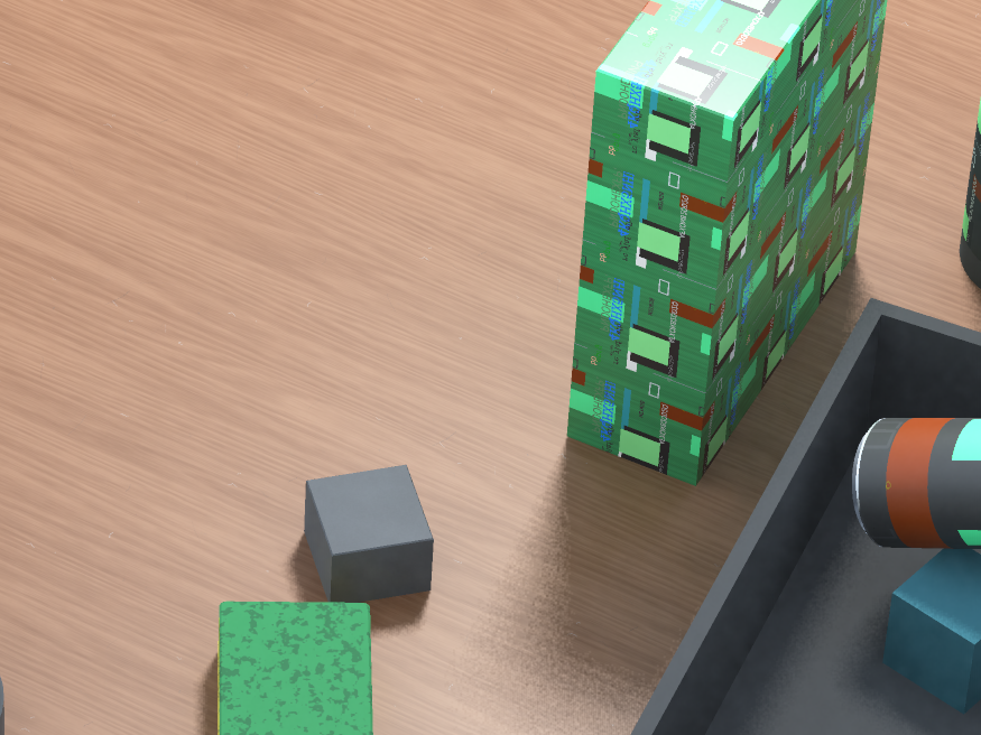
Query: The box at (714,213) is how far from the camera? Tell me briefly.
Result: 7.9ft or so.
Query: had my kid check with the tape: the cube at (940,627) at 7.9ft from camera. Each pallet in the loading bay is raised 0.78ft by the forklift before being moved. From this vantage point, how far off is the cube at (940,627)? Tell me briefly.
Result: Using the given value, 7.9ft.
